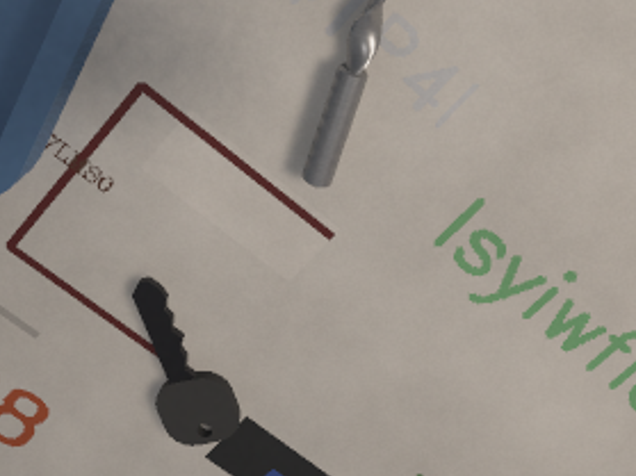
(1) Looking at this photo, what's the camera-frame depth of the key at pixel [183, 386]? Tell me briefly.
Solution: About 9.5 in.
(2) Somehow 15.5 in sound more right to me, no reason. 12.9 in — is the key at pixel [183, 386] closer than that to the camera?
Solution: Yes.
